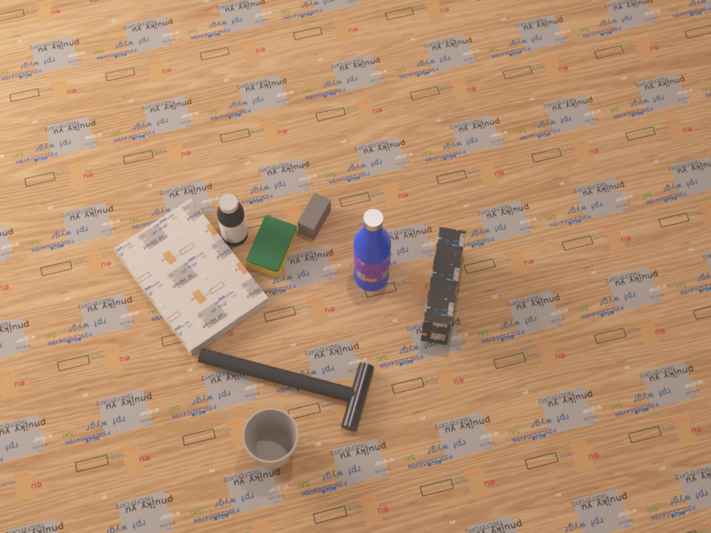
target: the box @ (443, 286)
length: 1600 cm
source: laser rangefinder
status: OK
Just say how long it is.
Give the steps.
1600 cm can't be right, so I'll go by the picture.
Distance ≈ 216.9 cm
Opposite edges: (433, 342), (452, 229)
Apparent size = √((452 − 433)² + (342 − 229)²) = 115 px
Focal length ≈ 1320 px
Real size = distance × apparent size / focal length = 216.9 × 115 / 1320 = 18.9 cm
